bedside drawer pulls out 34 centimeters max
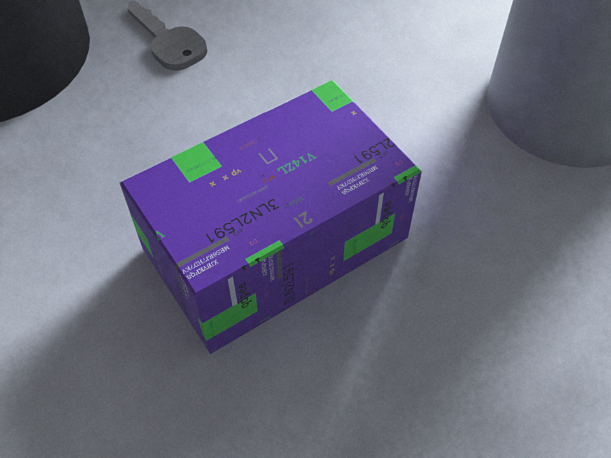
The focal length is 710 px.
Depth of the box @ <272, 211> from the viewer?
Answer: 21.3 centimeters
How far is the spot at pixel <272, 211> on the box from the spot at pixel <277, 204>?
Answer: 0.3 centimeters
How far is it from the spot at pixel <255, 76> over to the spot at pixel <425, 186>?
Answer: 8.9 centimeters
